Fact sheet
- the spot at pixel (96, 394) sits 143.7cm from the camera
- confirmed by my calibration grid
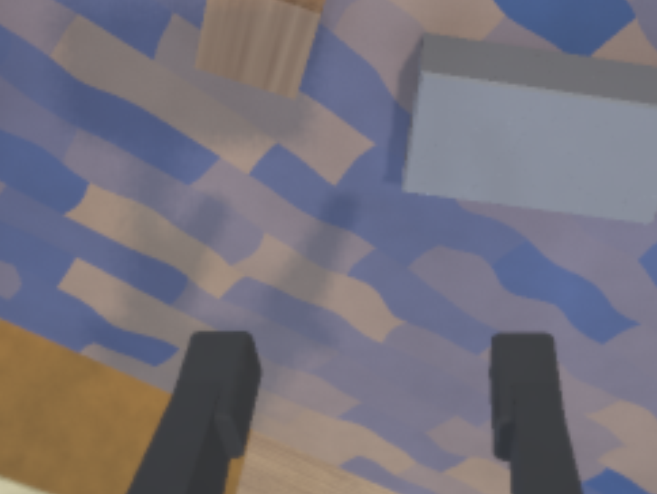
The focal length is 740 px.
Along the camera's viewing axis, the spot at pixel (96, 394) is 143.7cm out.
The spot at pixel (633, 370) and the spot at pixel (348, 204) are 13.4cm apart.
